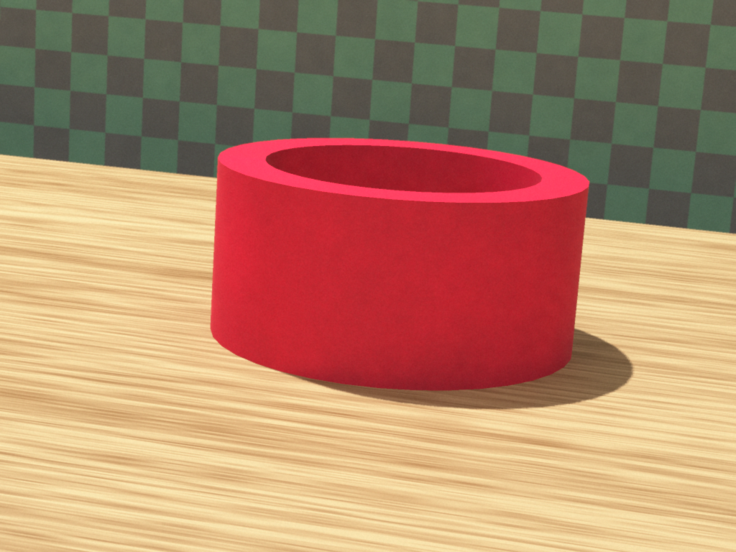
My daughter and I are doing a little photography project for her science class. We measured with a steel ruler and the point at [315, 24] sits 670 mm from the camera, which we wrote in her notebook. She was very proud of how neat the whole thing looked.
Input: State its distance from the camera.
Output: 670 mm
